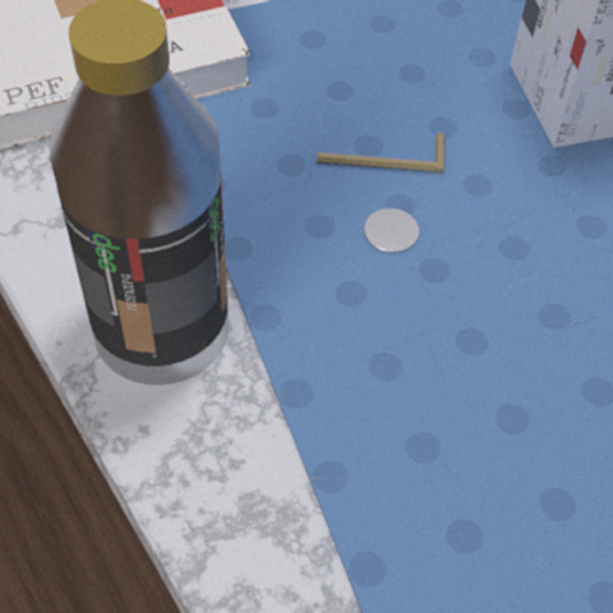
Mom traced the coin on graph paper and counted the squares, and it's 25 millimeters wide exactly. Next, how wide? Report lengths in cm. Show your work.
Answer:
Real size ≈ 2.5 cm (as stated)
So the width is 2.5 cm.
